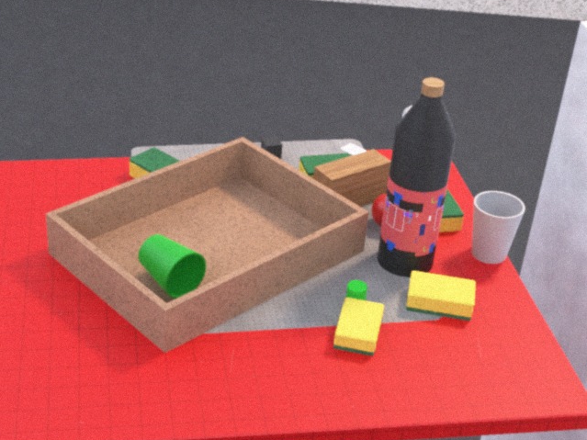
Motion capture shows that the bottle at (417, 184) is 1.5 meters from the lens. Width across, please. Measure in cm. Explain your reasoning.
Depth ≈ 150.0 cm (from the question)
Edges: (389, 172), (447, 182)
Size in the image = √((447 - 389)² + (182 - 172)²) = 59 px
Focal length ≈ 1030 px
Real size = depth · size in the image / focal length = 150.0 · 59 / 1030 = 8.6 cm
